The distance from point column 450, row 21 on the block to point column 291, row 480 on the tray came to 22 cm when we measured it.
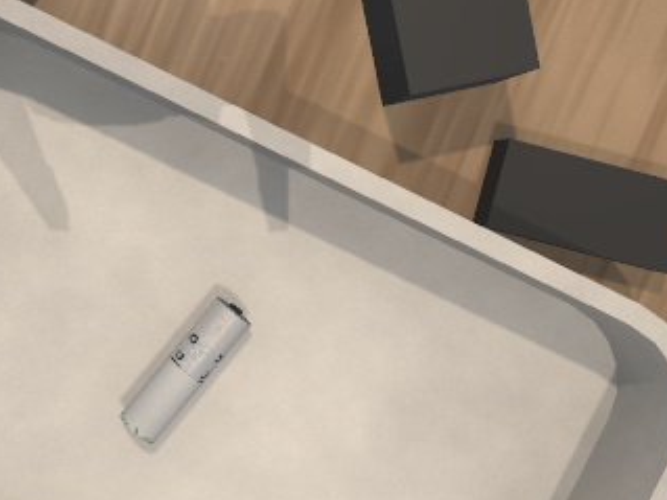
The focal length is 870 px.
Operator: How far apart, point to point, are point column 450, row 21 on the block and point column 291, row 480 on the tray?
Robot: 22 cm
